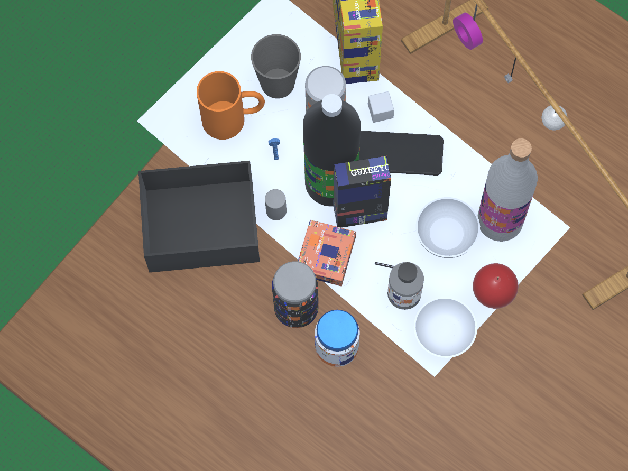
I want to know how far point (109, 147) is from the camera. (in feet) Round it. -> 11
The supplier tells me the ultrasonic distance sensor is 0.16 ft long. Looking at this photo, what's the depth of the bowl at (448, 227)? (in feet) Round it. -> 9
